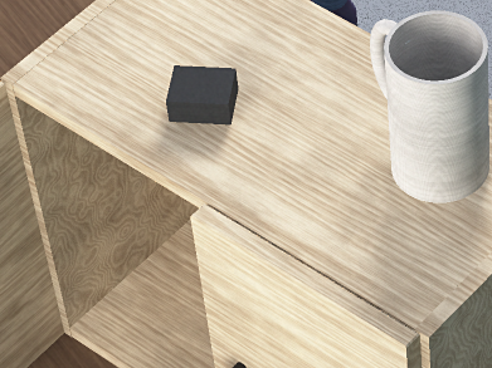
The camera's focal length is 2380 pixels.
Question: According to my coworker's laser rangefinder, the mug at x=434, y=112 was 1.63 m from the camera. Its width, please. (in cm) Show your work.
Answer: Distance from the camera ≈ 163.0 cm, as given
Edge pixels: (389, 115), (487, 97)
Apparent size = sqrt((487 - 389)^2 + (115 - 97)^2) = 100 px
Real size = distance from the camera * apparent size / focal length = 163.0 * 100 / 2380 = 6.8 cm
